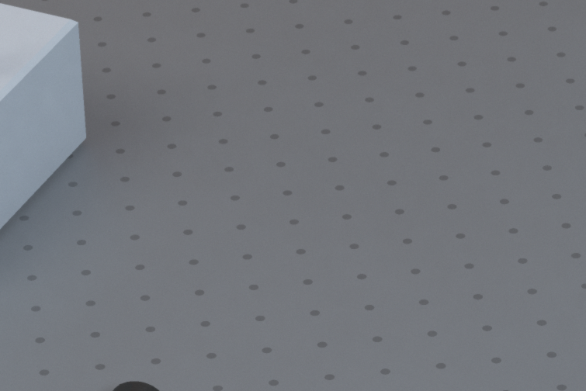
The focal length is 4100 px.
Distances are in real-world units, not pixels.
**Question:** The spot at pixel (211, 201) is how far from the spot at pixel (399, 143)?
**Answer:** Around 0.08 m.

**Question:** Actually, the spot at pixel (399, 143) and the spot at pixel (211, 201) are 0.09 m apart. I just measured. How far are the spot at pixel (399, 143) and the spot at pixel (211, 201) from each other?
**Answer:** 0.09 m.

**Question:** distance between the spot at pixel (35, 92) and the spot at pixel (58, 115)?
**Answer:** Around 0.03 m.

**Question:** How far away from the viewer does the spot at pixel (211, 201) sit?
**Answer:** Around 1.73 m.

